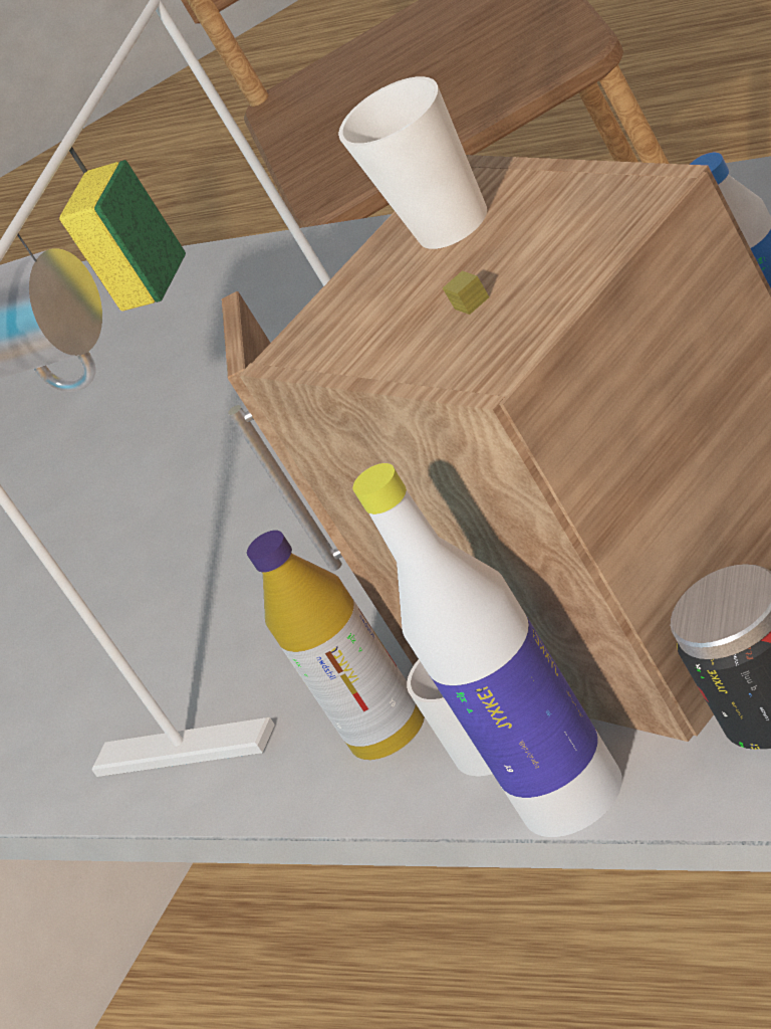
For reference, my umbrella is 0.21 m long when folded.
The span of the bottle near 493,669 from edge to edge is 0.07 m.
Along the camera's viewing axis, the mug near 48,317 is 2.27 m out.
